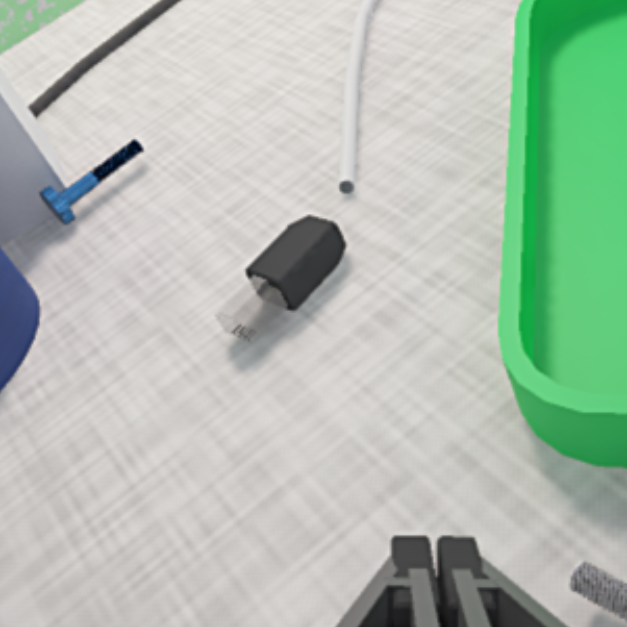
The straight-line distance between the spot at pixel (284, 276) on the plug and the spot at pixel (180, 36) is 20.9 cm.
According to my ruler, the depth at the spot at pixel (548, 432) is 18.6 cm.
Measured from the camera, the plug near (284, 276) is 24.5 cm away.
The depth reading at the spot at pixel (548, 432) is 18.6 cm.
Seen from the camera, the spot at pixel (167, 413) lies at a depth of 24.3 cm.
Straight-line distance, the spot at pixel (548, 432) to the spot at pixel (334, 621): 5.8 cm.
